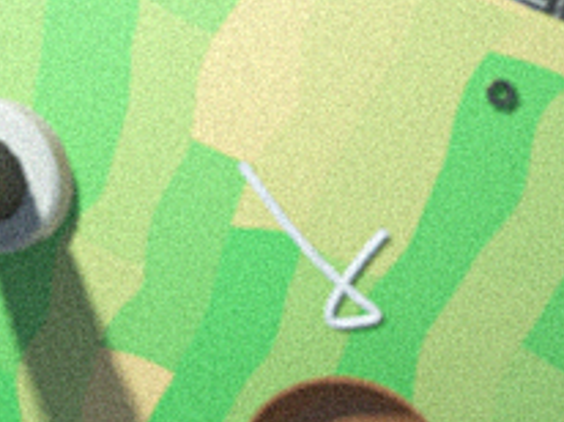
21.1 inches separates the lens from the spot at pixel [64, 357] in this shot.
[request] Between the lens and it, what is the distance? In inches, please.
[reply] 21.1 inches
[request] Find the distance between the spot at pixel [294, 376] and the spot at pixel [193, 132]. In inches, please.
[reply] 7.2 inches
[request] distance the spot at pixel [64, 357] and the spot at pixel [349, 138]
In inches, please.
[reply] 10.6 inches
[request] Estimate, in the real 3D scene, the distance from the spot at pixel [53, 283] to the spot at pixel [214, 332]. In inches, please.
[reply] 5 inches
